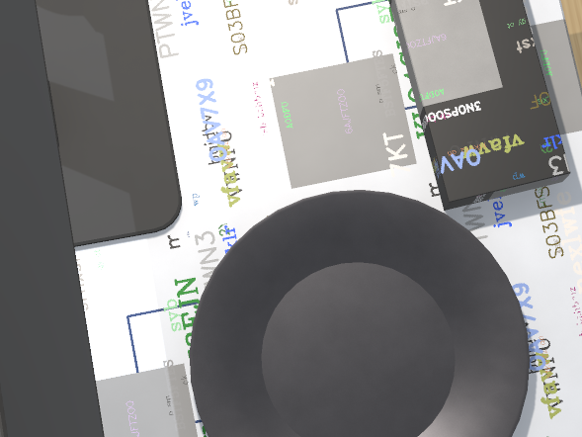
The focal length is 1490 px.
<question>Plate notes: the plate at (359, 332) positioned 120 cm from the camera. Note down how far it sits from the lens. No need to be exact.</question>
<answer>Relative to the camera, the plate at (359, 332) sits at a depth of 120 cm.</answer>
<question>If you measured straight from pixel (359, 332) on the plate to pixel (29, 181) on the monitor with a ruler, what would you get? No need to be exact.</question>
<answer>A straight line from pixel (359, 332) on the plate to pixel (29, 181) on the monitor would be 35 cm long.</answer>
